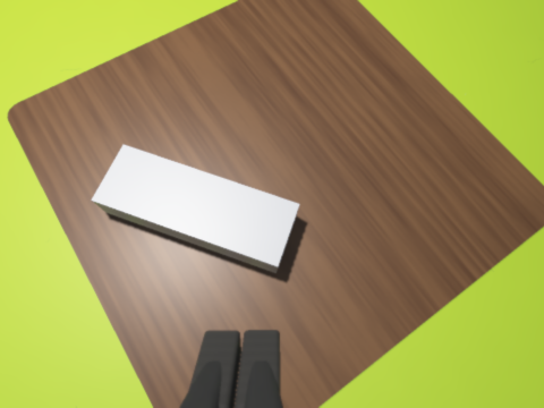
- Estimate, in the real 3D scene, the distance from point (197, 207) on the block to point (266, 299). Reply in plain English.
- From point (197, 207) on the block to point (266, 299) it is 0.06 meters.
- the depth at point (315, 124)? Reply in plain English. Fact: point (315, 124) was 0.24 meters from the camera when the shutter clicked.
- The camera sees point (315, 124) at a depth of 0.24 meters.
